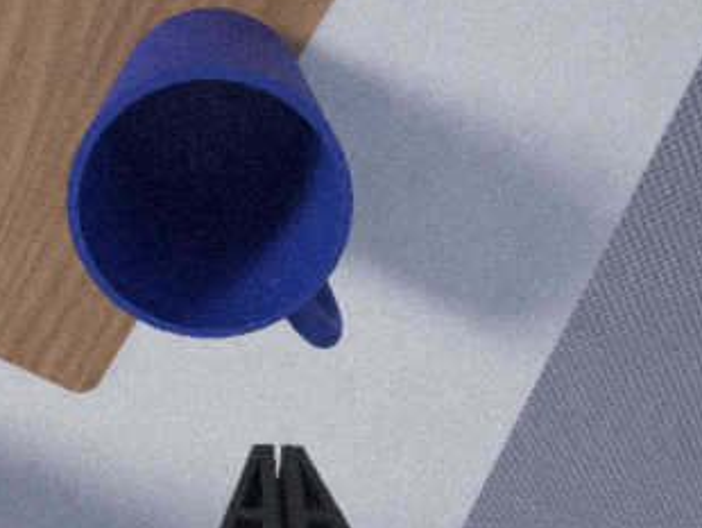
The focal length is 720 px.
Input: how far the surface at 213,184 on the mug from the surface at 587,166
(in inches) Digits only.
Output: 5.7
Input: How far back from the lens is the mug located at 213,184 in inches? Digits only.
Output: 11.1
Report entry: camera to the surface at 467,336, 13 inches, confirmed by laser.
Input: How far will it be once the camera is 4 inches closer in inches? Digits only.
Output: 9
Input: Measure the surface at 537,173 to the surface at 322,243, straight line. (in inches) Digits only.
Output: 5.3
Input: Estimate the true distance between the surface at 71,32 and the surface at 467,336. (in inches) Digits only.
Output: 8
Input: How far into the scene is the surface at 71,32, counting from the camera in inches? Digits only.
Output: 9.8
